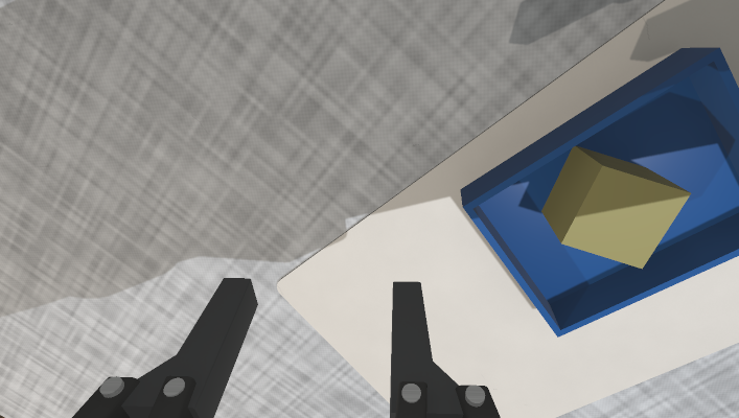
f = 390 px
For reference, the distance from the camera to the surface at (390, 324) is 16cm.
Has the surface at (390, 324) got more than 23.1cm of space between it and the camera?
no
